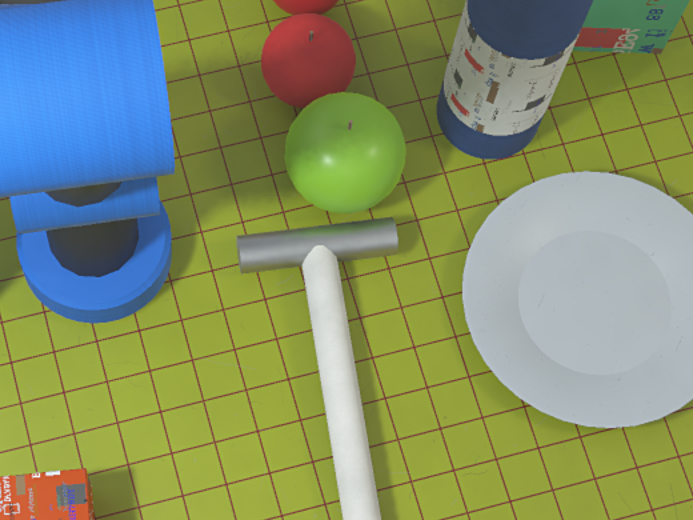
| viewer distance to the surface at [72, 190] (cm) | 83.2 |
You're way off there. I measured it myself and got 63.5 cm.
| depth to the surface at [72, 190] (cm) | 63.5 |
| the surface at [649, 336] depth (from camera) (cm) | 87.4 |
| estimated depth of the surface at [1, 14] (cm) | 51.1 |
